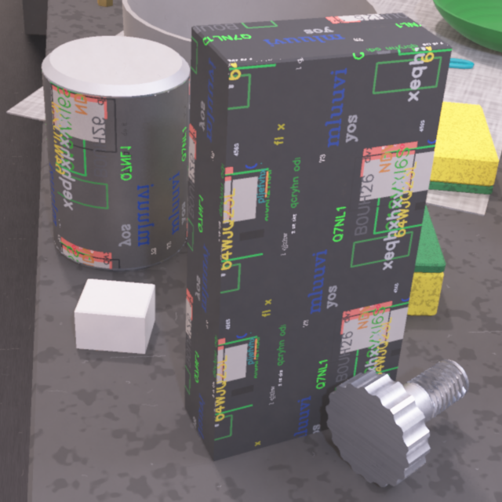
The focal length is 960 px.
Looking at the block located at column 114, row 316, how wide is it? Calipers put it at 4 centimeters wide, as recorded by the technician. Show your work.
Physical span = 4.0 cm (your figure)
So the width is 4.0 cm.
